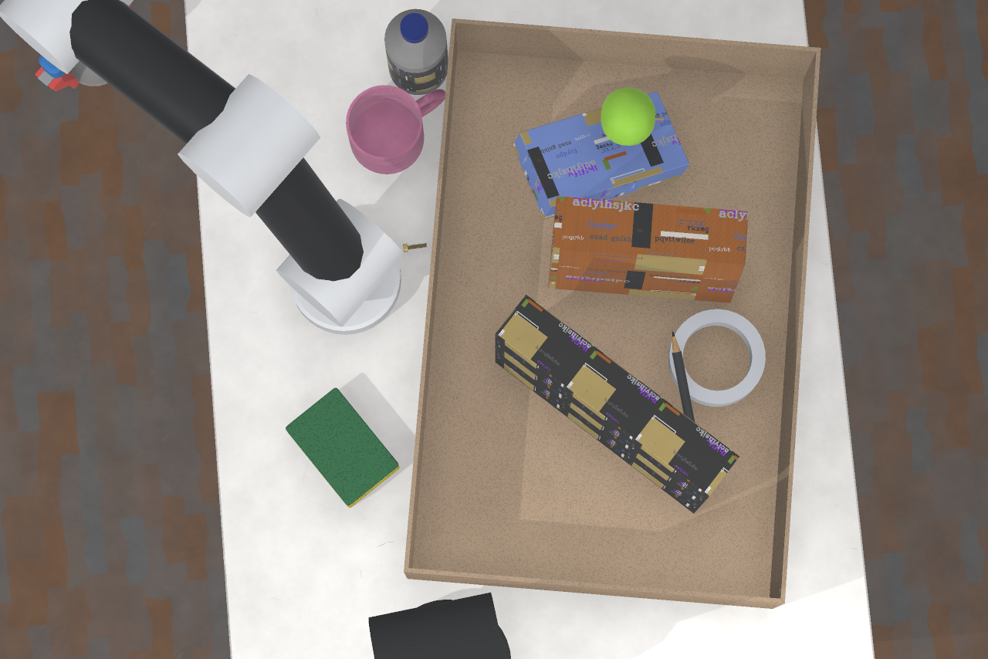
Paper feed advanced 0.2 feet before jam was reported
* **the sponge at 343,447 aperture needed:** 0.2 feet.
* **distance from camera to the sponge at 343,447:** 9.4 feet.
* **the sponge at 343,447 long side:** 0.4 feet.
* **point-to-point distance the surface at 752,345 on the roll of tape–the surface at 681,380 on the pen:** 0.3 feet.
